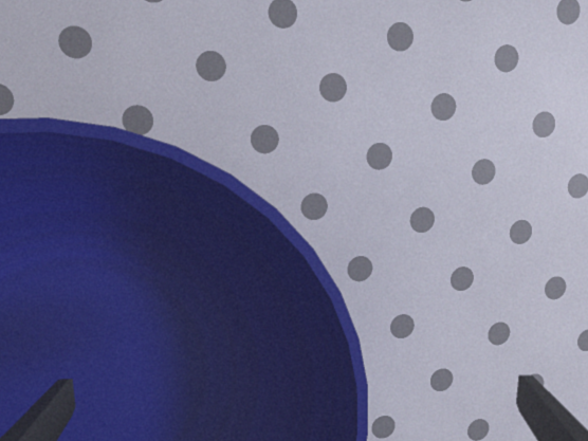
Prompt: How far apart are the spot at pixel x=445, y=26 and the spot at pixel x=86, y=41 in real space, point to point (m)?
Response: 0.108 m

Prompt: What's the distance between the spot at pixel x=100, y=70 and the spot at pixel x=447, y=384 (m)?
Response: 0.155 m

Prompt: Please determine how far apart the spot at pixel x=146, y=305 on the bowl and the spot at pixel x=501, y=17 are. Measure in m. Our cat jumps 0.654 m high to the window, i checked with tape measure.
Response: 0.144 m

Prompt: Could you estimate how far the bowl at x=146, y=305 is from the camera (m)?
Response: 0.165 m

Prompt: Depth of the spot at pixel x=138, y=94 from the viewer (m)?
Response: 0.157 m

